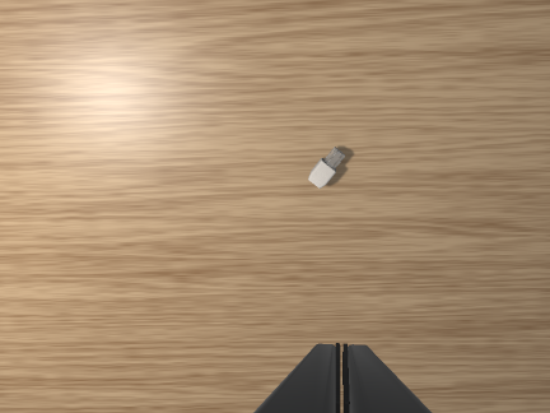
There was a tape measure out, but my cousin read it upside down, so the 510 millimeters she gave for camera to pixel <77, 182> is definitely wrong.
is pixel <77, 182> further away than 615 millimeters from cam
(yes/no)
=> no
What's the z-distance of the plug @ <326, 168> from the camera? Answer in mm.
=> 415 millimeters
